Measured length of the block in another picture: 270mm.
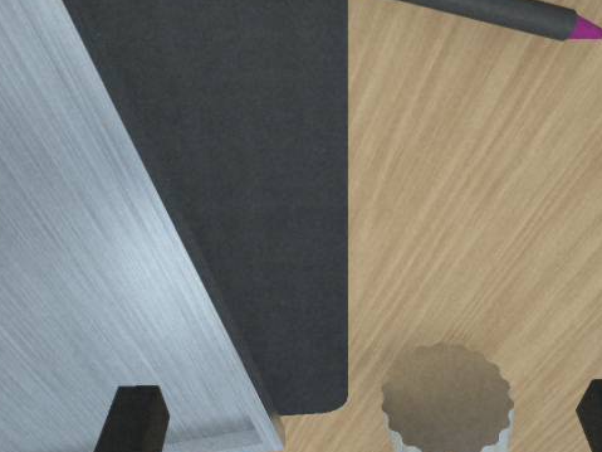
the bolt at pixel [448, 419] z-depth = 191mm
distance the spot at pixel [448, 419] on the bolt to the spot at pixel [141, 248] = 121mm
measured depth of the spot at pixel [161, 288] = 188mm
